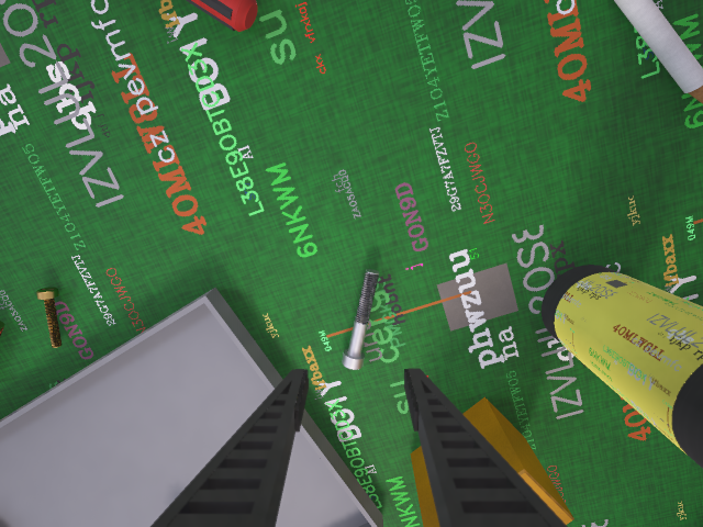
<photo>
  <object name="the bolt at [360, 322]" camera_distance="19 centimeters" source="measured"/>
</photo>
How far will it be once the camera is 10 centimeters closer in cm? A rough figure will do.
9 centimeters.
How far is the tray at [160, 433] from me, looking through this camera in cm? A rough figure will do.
22 centimeters.
